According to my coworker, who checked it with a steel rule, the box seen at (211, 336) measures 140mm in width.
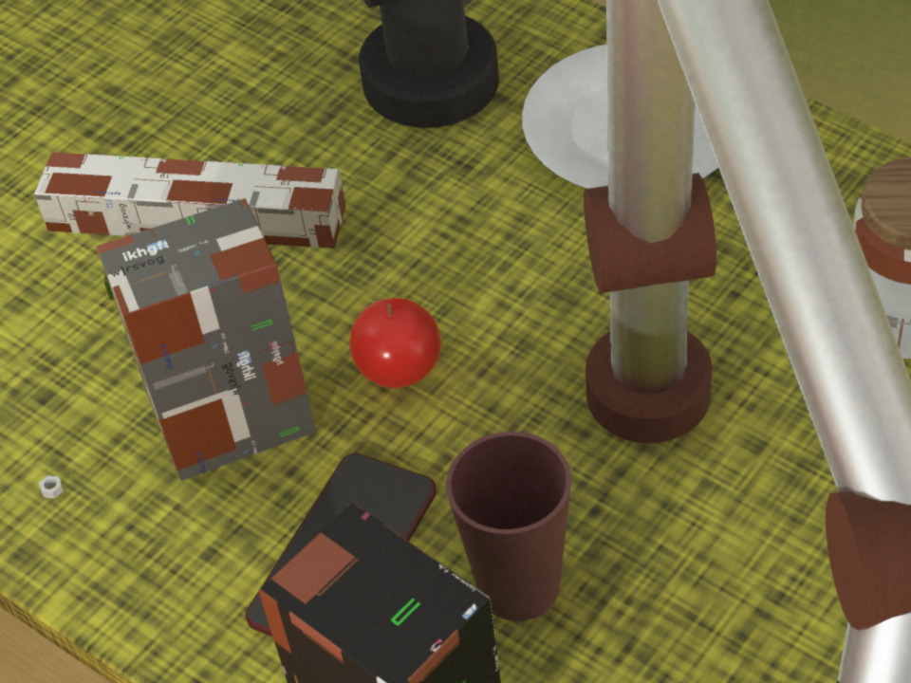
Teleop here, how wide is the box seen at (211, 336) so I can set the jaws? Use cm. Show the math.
Physical span = 14.0 cm (as stated)
So the width is 14.0 cm.
